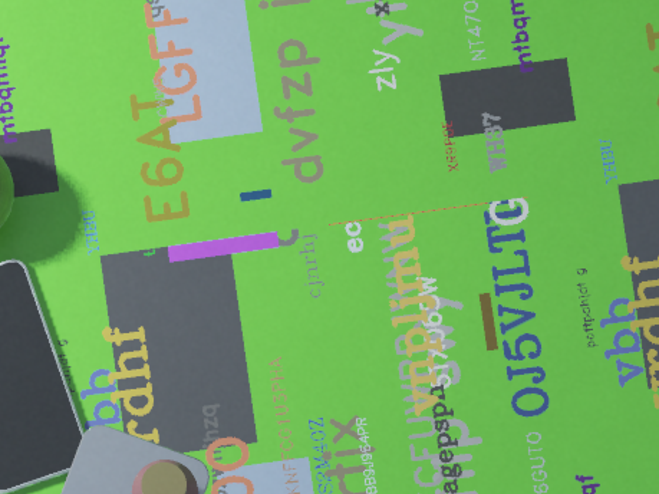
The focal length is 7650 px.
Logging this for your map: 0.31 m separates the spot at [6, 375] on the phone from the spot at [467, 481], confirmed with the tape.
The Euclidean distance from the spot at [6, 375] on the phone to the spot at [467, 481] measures 0.31 m.
